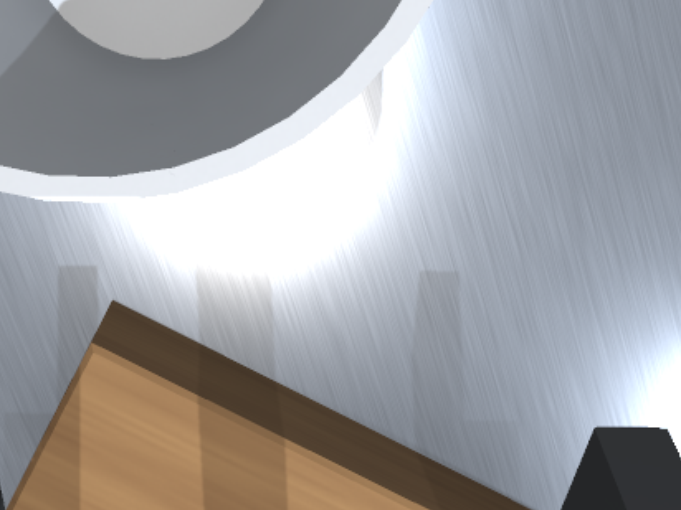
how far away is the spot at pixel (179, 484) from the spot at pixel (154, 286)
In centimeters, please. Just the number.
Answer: 5.1
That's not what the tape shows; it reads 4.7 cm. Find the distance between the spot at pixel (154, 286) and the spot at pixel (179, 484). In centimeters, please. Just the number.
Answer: 4.7
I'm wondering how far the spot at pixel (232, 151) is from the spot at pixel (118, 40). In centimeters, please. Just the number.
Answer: 10.3
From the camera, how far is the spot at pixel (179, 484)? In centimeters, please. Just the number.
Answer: 17.9
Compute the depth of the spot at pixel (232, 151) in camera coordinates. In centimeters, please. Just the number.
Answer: 10.1
